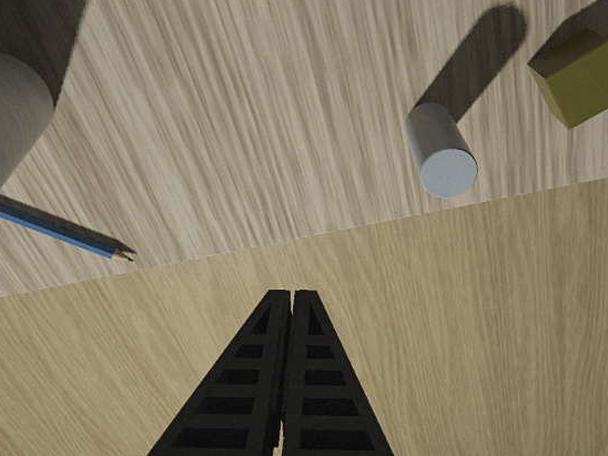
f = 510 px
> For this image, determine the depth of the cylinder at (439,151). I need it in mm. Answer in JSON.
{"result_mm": 261}
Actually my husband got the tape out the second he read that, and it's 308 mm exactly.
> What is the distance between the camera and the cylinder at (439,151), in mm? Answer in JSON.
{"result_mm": 308}
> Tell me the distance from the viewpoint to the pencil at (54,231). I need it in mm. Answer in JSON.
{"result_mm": 442}
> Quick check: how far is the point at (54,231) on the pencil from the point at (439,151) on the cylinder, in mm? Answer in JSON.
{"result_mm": 325}
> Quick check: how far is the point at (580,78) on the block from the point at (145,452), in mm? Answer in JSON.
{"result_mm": 1988}
